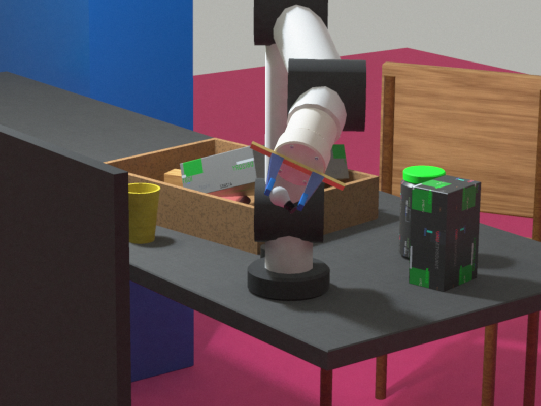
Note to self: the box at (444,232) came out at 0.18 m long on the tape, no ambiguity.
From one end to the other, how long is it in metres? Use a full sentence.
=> The overall length of the box at (444,232) works out to 0.18 m.
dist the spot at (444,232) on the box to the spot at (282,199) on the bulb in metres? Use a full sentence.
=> The segment joining the spot at (444,232) on the box and the spot at (282,199) on the bulb has a length of 0.5 m.
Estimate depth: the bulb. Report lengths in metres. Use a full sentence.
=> The scene depth at the bulb is 2.01 m.
